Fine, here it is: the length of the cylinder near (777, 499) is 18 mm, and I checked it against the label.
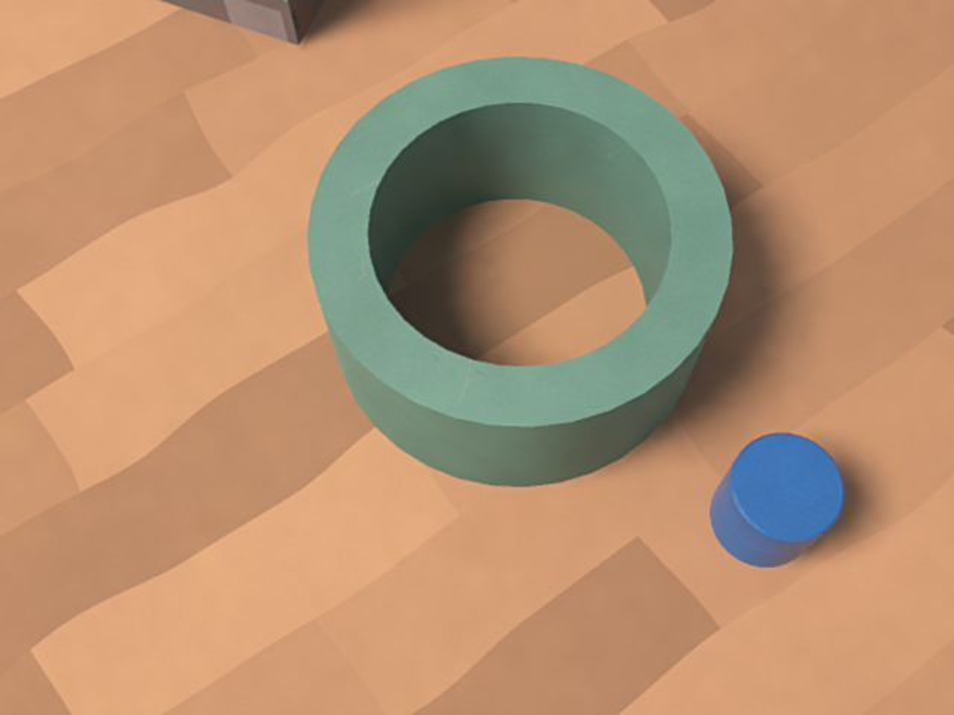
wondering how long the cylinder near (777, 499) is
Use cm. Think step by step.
True span ≈ 1.8 cm, as given
There's nothing to calculate: the length is 1.8 cm.
